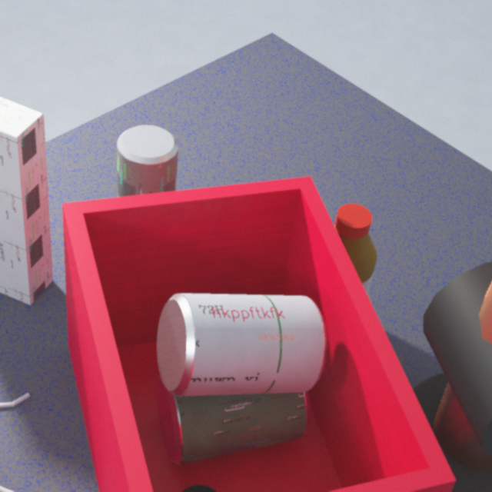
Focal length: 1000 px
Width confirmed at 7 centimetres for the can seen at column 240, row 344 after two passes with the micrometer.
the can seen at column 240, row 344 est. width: 7 centimetres
